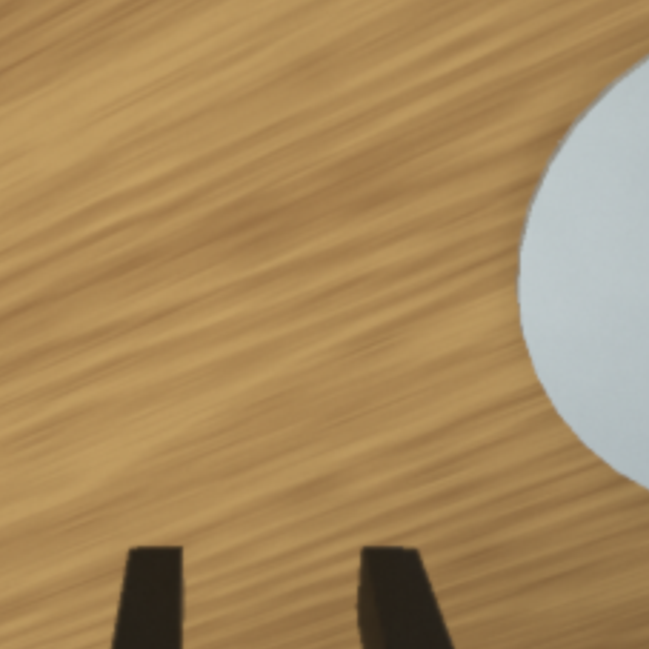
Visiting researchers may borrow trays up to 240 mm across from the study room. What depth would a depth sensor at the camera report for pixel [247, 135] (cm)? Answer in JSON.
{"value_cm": 19.5}

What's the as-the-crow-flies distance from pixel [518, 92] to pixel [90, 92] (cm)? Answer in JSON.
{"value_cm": 7.7}

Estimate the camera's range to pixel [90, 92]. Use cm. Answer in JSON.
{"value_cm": 19.3}

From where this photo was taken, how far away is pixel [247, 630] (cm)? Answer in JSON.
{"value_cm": 22.9}

